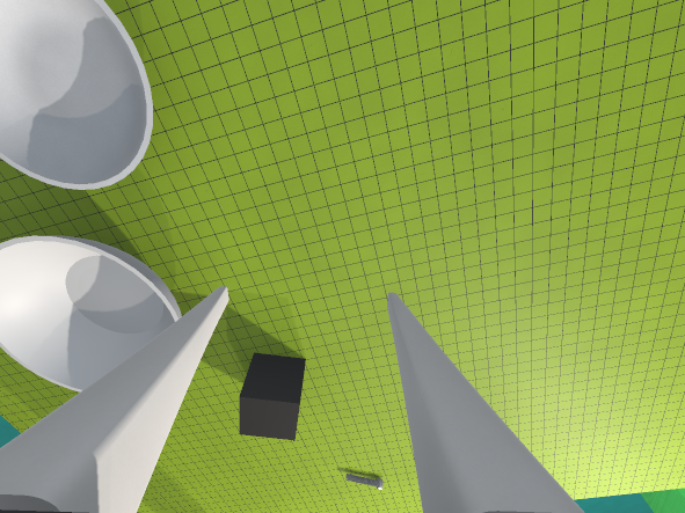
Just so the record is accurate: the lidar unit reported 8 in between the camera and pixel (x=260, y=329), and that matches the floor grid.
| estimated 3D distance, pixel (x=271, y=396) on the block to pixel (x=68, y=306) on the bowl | 5.1 in |
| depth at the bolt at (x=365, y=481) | 10.7 in |
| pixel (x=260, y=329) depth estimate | 8 in |
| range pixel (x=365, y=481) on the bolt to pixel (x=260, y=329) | 6.7 in |
